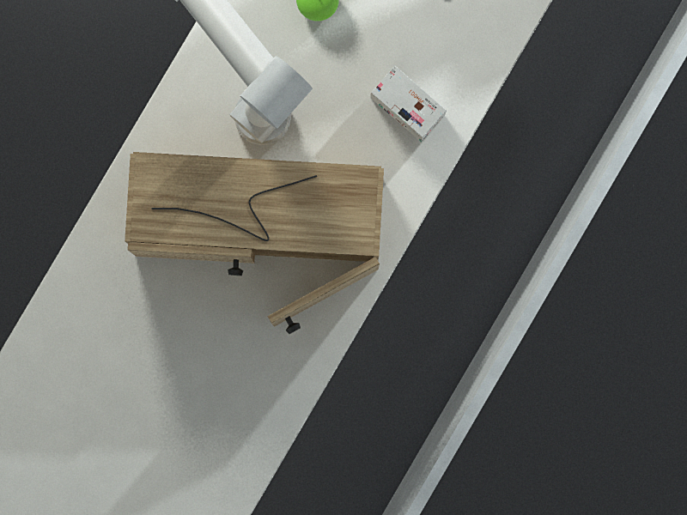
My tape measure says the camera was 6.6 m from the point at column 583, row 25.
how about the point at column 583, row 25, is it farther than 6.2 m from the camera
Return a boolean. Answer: True
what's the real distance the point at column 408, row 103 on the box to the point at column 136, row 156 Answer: Straight line: 0.6 m.
